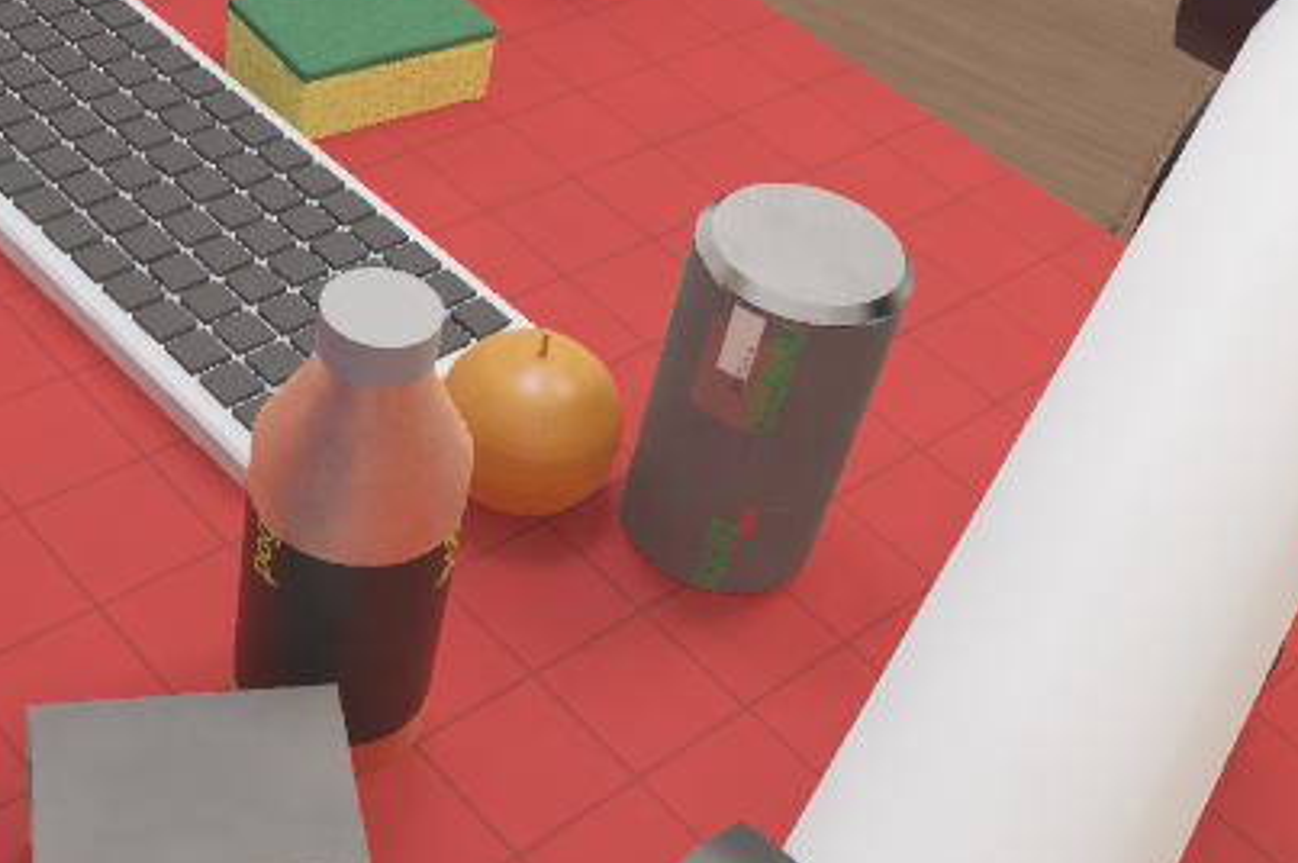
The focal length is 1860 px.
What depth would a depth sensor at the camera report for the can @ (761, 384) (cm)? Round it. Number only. 54
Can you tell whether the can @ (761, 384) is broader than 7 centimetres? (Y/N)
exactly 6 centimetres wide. N
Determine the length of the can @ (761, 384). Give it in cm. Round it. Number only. 12
